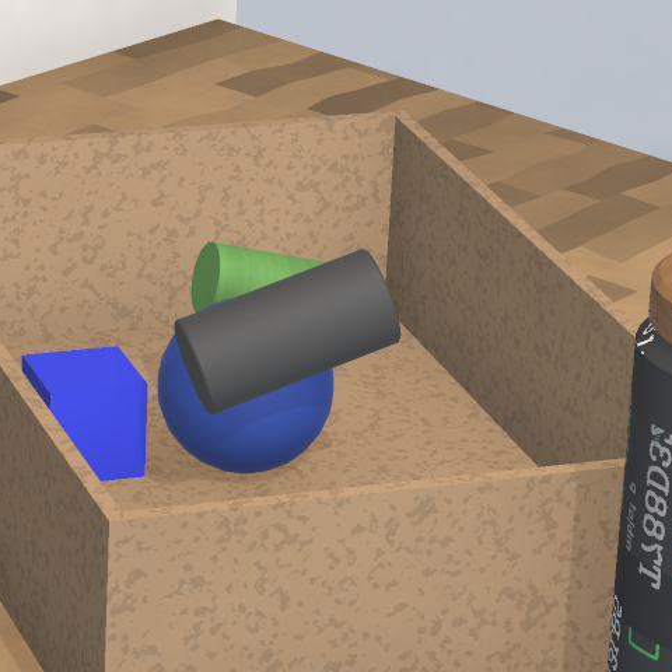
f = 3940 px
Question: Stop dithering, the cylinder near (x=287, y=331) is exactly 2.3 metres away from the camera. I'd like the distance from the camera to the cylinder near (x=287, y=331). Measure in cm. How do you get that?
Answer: Distance ≈ 230.0 cm (your figure)
There's nothing to calculate: the depth is 230.0 cm.
